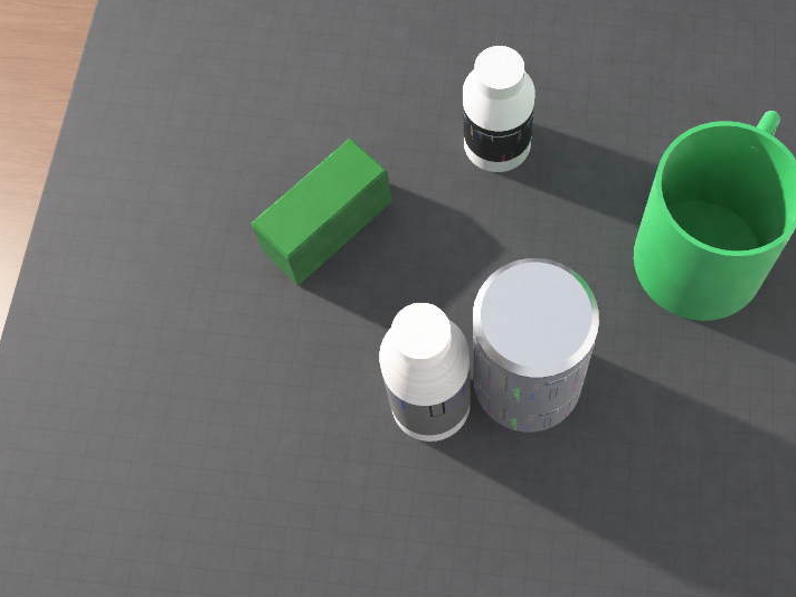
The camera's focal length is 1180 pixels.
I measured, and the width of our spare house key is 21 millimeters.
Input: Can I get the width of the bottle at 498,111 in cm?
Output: approx. 4.3 centimetres
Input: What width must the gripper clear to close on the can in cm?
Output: approx. 6.2 centimetres
